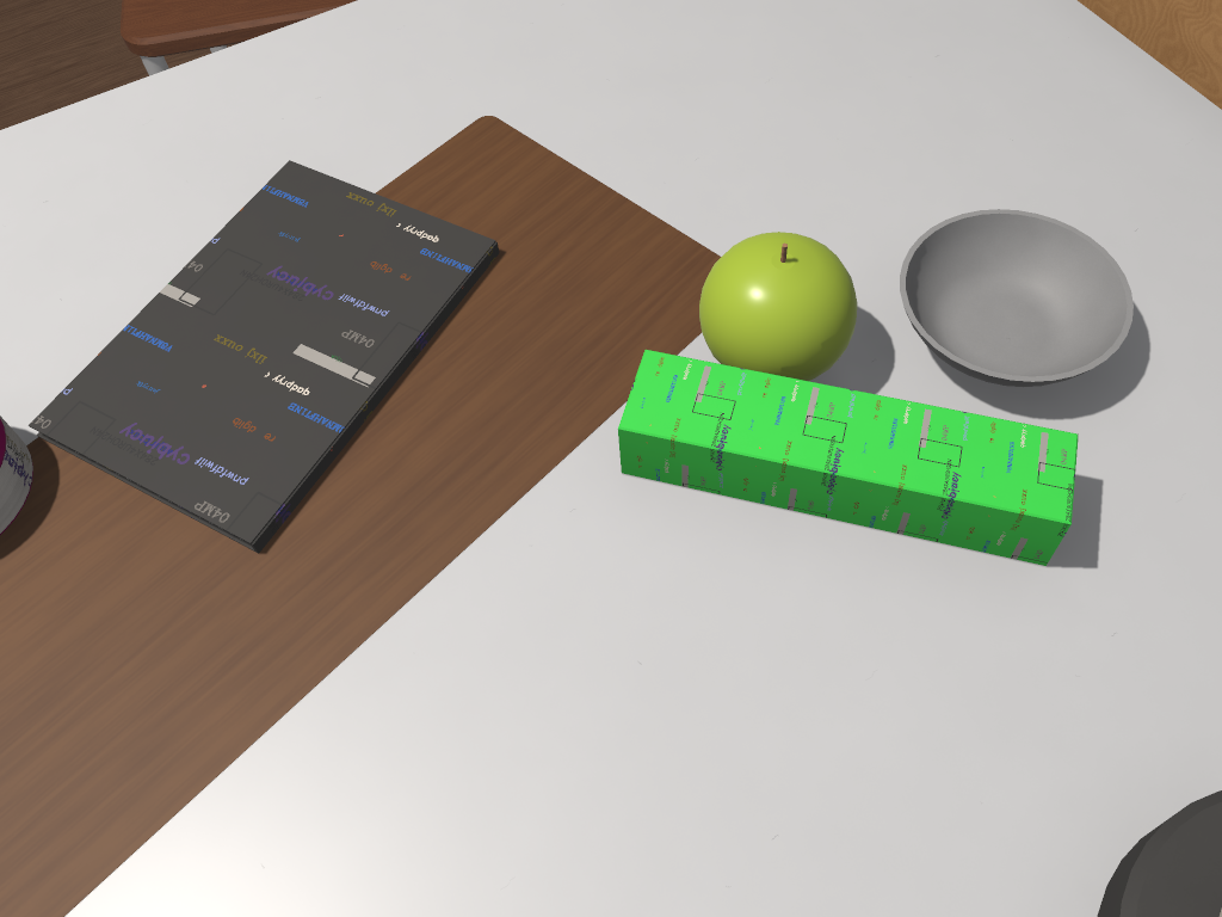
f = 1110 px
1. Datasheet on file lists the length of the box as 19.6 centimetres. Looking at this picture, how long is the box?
19.6 centimetres
